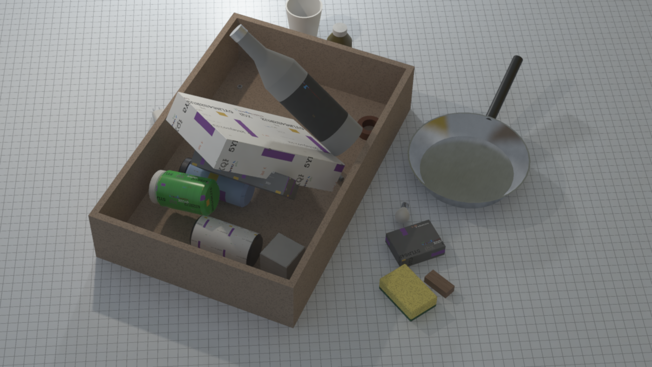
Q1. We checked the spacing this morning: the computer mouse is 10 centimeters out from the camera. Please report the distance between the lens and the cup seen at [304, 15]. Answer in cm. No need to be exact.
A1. 273 centimeters.

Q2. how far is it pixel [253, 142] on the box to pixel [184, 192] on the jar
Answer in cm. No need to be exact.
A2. 17 centimeters.

